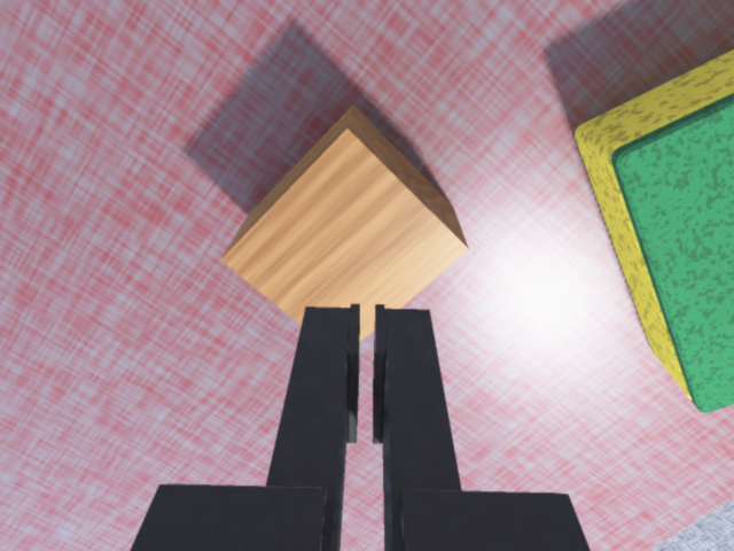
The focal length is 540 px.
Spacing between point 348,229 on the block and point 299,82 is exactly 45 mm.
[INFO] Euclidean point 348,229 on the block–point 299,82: 45 mm.
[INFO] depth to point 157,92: 145 mm.
